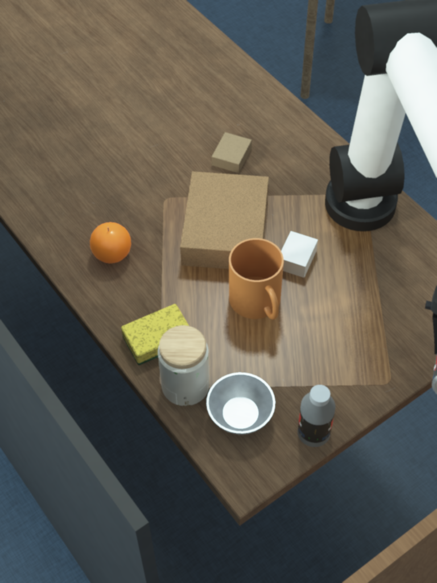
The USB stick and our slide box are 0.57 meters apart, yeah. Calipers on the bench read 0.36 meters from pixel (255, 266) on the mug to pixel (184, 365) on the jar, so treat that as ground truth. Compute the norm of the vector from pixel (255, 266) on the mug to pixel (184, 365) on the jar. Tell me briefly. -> I get 0.36 meters.
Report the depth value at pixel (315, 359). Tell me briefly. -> The depth is 1.93 meters.
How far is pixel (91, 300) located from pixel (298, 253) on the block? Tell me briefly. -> I get 0.45 meters.
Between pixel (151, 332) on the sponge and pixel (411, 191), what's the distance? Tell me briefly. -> I get 1.71 meters.
